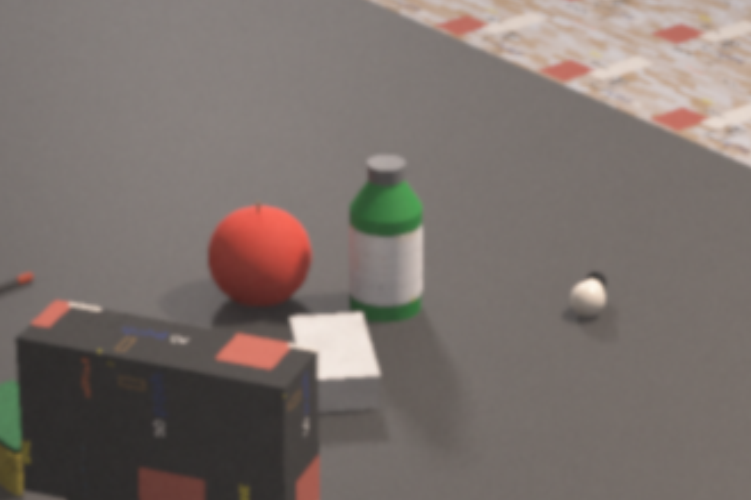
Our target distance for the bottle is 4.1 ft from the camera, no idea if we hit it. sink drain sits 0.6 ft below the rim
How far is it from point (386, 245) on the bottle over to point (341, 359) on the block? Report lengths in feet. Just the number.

0.4

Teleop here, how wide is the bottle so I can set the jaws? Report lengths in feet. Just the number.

0.2

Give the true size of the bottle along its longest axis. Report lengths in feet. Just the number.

0.4

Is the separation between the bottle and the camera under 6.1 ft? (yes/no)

No

